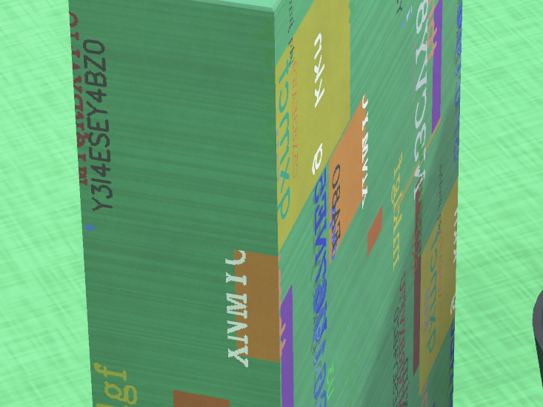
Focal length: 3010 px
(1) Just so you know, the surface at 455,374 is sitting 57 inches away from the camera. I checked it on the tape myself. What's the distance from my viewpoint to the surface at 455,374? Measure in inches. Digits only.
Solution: 57
